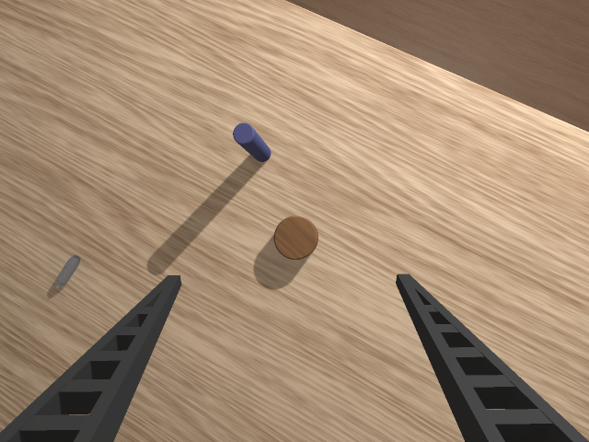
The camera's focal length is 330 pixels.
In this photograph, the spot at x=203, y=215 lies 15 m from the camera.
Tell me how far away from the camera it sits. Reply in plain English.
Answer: 15 m can't be right. It looks like about 15 in.
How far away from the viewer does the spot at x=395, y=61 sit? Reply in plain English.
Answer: Depth: 14.2 in.
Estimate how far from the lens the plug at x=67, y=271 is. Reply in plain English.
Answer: Depth: 15.3 in.
